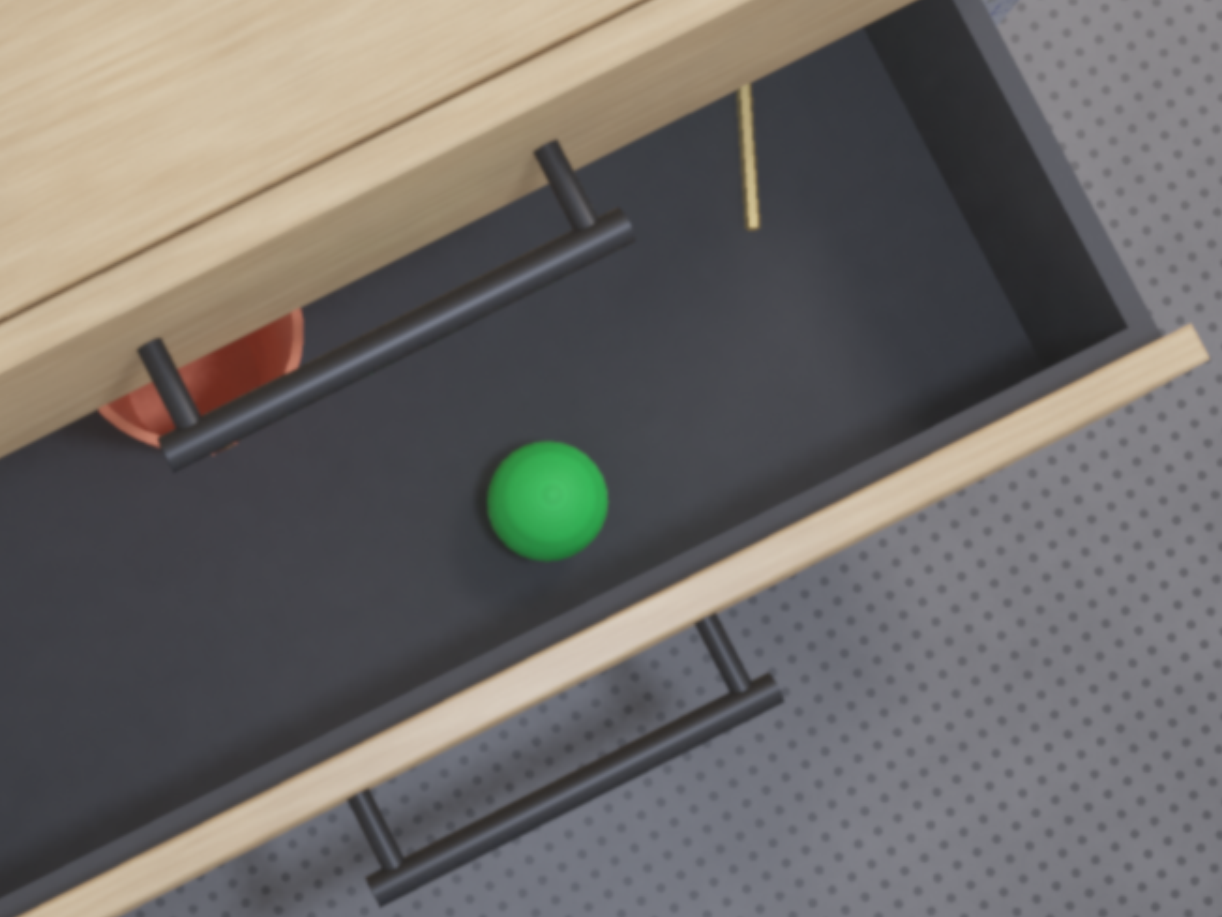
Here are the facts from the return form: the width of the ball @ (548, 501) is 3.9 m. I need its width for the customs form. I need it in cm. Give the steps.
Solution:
3.9 m can't be right, so I'll go by the picture.
Distance from the camera: about 108.7 cm
Edges: (505, 543), (589, 459)
Apparent size = sqrt((589 - 505)^2 + (543 - 459)^2) = 119 px
Focal length: about 3310 px
Actual size = distance from the camera * apparent size / focal length = 108.7 * 119 / 3310 = 3.9 cm
